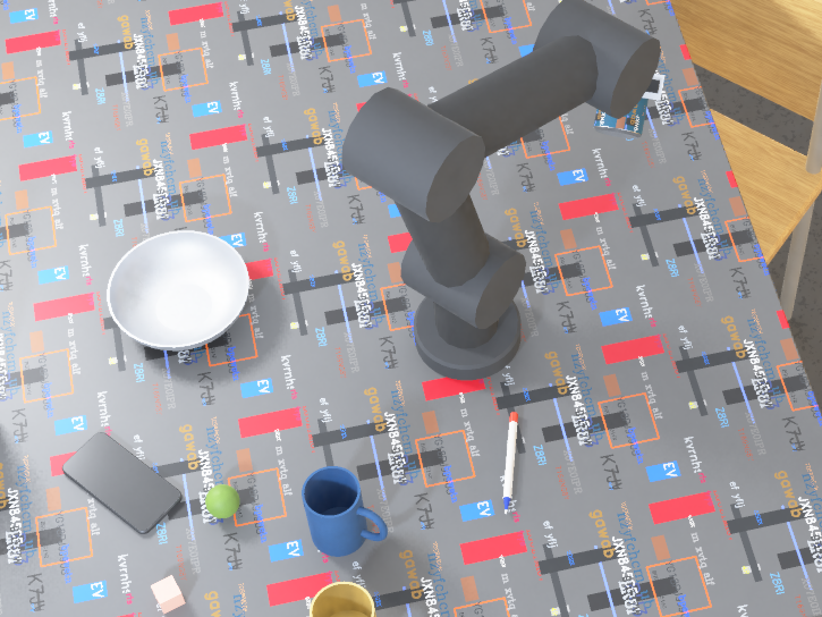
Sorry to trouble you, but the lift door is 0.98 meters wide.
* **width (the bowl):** 0.18 meters
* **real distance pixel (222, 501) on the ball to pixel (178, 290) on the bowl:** 0.36 meters
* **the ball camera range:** 2.29 meters
